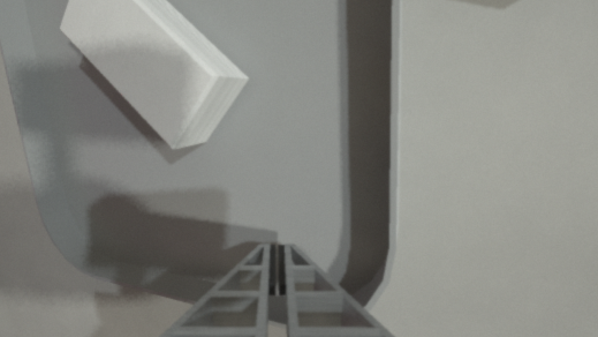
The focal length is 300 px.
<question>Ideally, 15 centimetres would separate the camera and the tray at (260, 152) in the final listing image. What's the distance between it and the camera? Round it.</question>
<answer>~13 centimetres.</answer>
